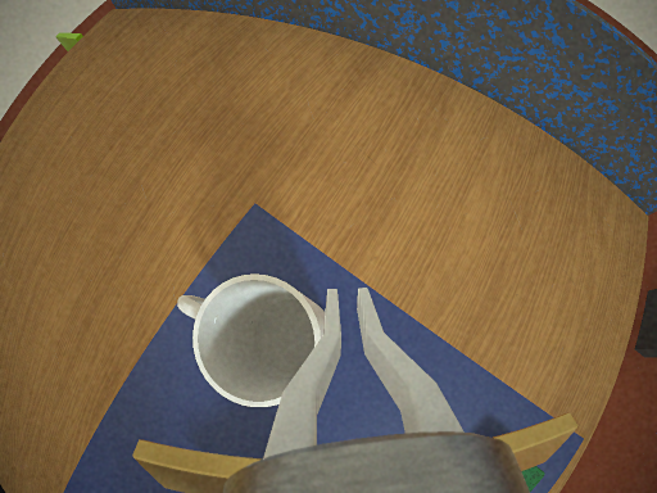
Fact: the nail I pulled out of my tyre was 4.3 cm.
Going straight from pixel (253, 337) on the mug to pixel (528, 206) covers 29 cm.
